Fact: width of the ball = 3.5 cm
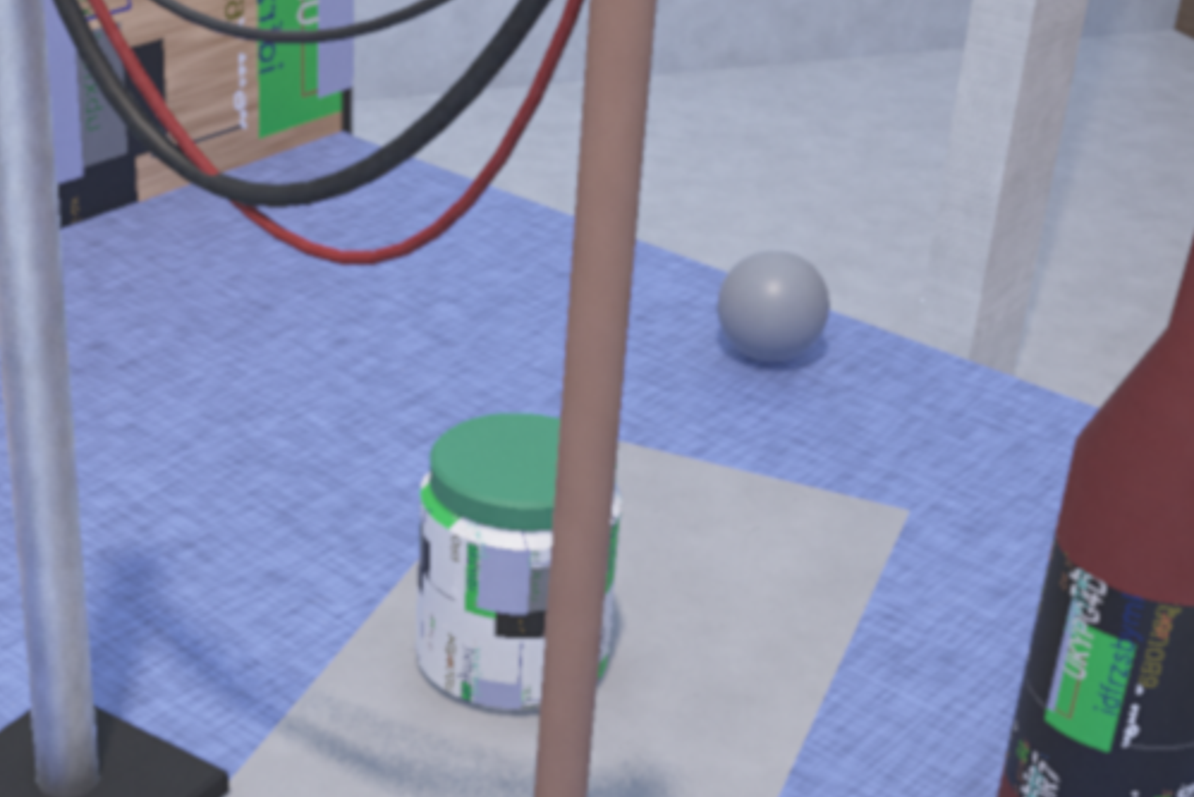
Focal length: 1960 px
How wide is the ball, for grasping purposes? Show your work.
Real size = 3.5 cm, as given
No estimate is needed, so the answer is 3.5 cm.
